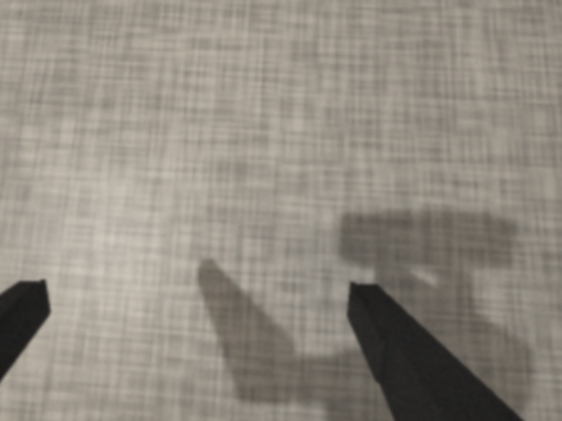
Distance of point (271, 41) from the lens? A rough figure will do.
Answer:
Point (271, 41) sits about 20 centimetres away.
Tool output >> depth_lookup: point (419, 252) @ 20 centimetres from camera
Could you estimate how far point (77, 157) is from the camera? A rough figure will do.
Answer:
18 centimetres from the camera.
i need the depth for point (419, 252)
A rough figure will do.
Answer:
The stated value is 20 centimetres.
